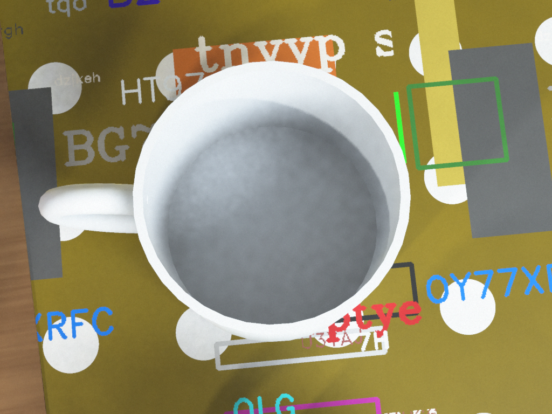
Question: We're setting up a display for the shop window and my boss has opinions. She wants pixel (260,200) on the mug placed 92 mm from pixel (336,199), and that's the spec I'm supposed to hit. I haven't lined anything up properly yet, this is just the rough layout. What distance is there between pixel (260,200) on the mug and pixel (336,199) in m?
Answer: 0.03m.

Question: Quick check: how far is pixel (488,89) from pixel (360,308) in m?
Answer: 0.101m.

